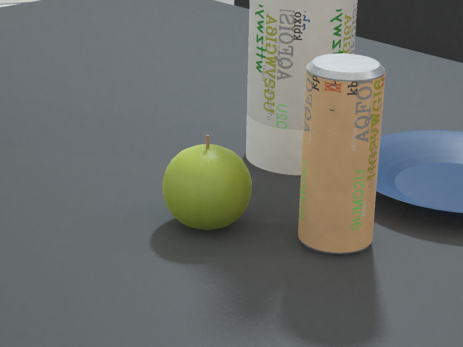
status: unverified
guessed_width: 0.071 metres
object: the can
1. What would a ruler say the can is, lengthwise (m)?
0.14
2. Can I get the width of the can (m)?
0.052
